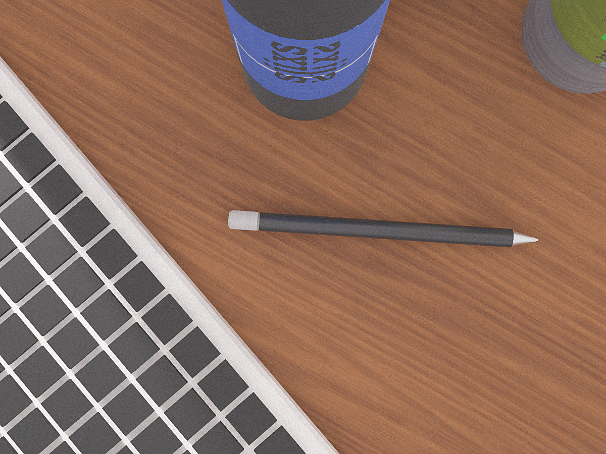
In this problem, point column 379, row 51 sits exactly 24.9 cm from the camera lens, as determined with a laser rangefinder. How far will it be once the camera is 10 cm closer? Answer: 14.9 cm
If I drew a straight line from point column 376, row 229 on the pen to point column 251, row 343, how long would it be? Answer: 5.8 cm
